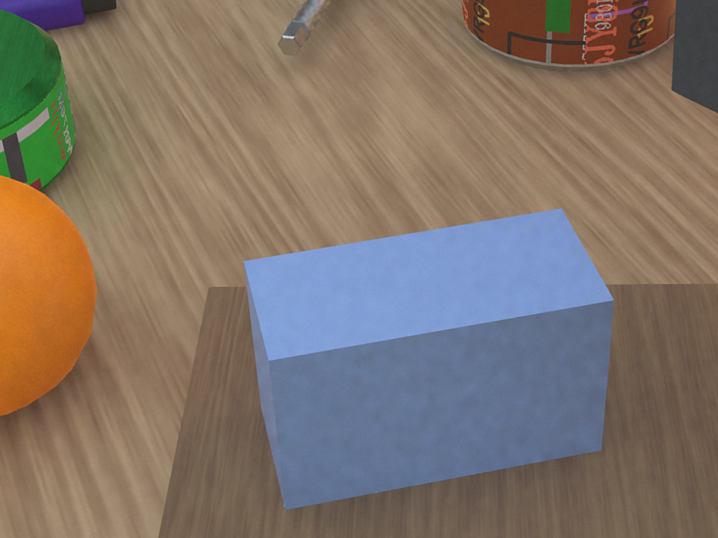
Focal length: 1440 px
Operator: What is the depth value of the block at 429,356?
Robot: It's 30.4 cm away.
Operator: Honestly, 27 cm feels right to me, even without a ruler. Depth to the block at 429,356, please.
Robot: Roughly 30.4 cm from the viewpoint.
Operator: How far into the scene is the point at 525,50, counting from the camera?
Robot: It's roughly 46.5 cm from the lens.
